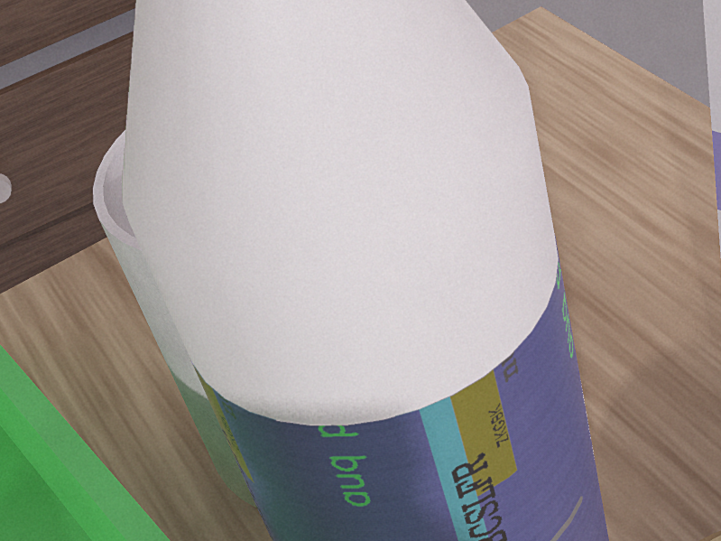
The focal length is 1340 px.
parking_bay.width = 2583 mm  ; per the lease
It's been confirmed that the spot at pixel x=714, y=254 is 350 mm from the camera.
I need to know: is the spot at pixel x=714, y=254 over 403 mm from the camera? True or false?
false

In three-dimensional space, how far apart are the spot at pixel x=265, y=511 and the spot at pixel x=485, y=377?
about 49 mm

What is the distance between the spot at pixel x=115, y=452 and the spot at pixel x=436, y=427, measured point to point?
about 182 mm

